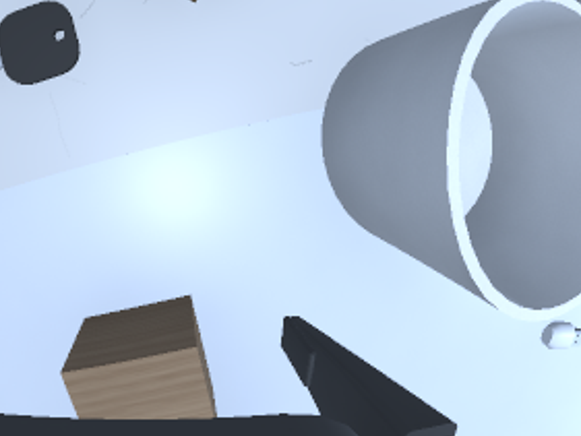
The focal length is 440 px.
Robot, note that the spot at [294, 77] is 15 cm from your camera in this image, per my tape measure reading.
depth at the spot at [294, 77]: 15 cm
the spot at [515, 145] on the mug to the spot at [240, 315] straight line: 12.4 cm
